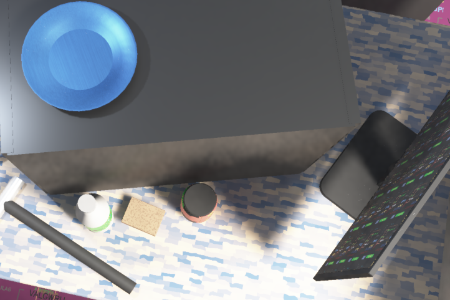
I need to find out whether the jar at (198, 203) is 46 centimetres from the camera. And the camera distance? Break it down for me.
Actual span: about 6.4 cm
Edges: (183, 195), (214, 210)
Span in pixels = sqrt((214 - 183)^2 + (210 - 195)^2) = 34 px
Focal length: about 690 px
Depth = focal length * actual span / span in pixels = 690 * 6.4 / 34 = 129.9 cm
